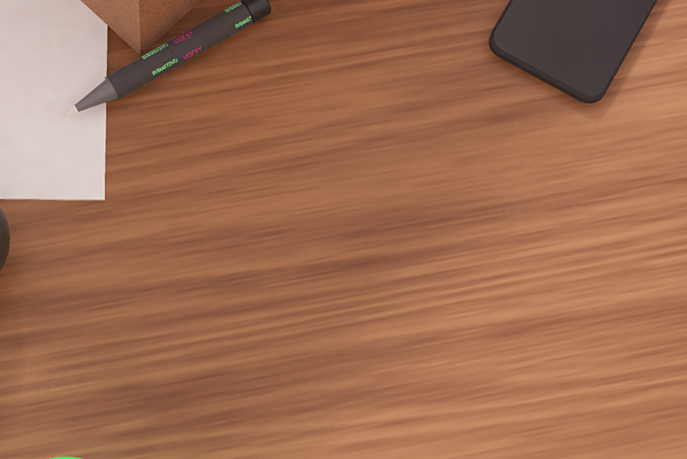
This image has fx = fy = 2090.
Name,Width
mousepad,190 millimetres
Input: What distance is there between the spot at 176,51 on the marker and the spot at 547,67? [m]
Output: 0.213
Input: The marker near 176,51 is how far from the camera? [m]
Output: 1.182
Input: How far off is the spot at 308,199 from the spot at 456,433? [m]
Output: 0.156
